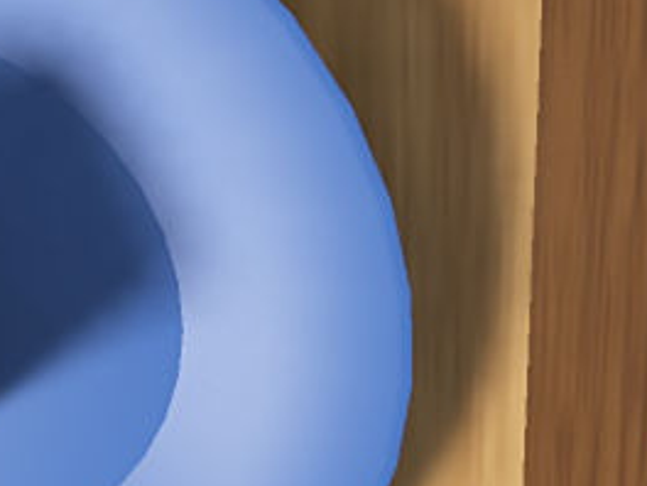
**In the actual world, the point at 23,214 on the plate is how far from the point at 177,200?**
approx. 3 cm

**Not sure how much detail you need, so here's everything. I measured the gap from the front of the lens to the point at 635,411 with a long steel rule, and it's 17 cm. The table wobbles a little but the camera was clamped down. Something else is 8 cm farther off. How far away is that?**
25 cm

